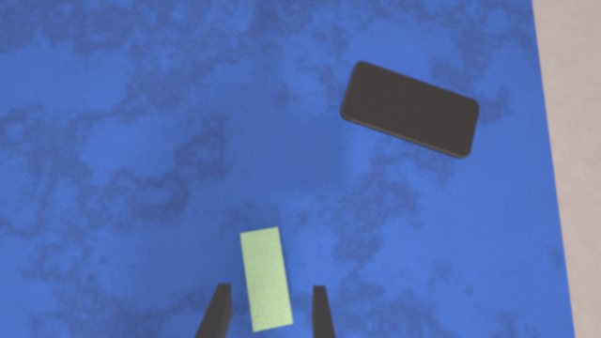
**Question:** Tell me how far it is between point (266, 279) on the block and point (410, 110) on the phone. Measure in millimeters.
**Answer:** Somewhere around 234mm.

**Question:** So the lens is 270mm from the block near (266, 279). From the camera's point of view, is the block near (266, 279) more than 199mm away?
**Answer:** Yes.

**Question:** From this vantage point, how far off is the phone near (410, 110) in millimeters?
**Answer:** It's 351mm away.

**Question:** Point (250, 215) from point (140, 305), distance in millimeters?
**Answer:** 130mm

